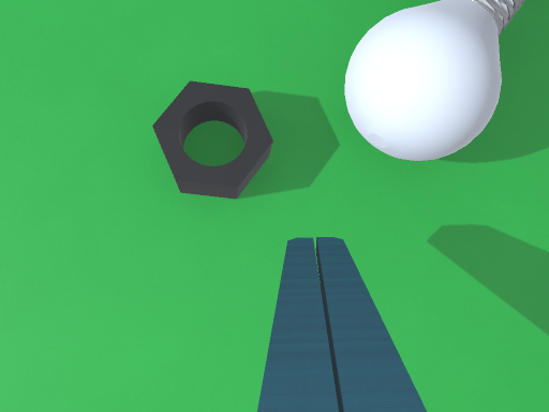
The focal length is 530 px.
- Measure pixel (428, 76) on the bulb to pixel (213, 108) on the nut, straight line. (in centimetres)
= 5
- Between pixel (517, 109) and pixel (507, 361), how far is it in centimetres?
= 7
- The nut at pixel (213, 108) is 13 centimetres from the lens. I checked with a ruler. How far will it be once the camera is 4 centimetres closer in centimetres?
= 9
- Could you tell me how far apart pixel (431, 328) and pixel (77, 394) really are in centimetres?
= 9
